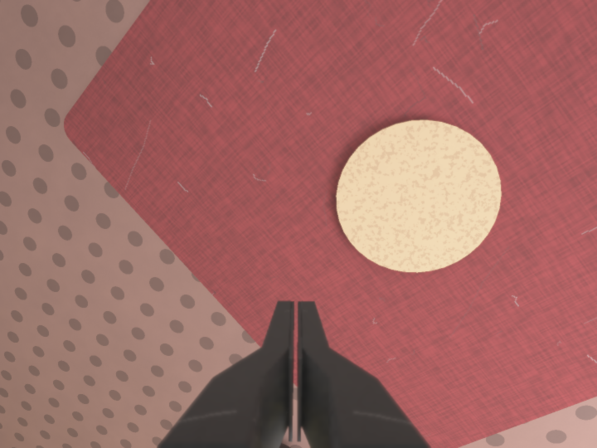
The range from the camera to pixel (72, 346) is 29.4 cm.
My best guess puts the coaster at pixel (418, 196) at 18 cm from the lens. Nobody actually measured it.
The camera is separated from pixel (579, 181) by 17.6 cm.
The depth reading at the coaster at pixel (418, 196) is 19.1 cm.
